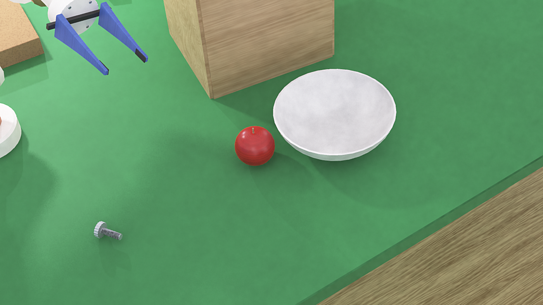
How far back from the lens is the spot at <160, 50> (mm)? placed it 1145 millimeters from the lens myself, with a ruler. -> 1145 millimeters
